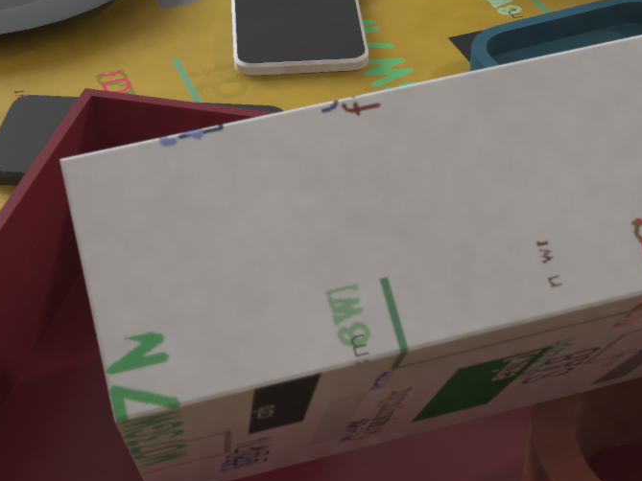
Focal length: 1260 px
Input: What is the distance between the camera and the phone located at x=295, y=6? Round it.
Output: Roughly 0.74 metres
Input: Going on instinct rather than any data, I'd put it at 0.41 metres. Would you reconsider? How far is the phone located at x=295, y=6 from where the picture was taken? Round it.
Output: Roughly 0.74 metres
